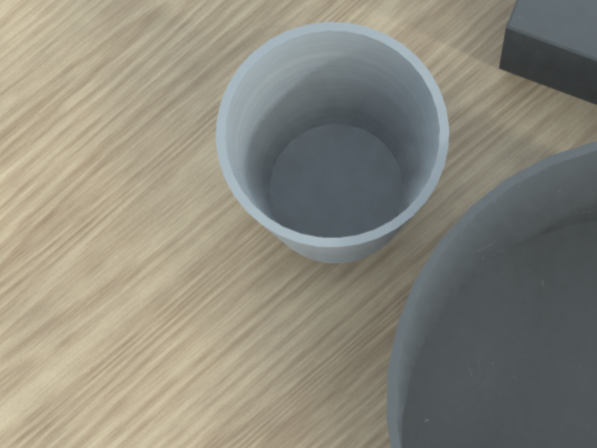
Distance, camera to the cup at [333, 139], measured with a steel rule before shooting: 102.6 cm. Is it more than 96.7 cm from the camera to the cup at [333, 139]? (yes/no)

yes

